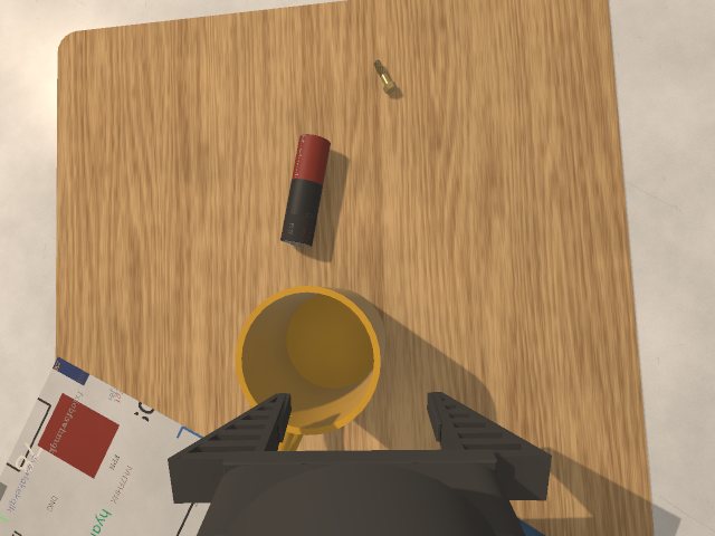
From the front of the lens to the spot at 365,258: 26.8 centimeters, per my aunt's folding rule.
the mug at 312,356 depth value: 26.4 centimeters.
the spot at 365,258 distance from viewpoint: 26.8 centimeters.
